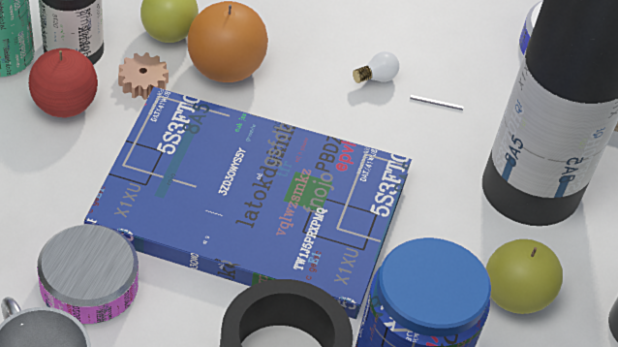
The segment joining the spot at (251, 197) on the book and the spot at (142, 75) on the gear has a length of 0.182 m.
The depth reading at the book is 1.083 m.
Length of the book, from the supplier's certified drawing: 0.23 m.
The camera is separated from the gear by 1.091 m.
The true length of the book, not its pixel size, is 0.23 m.
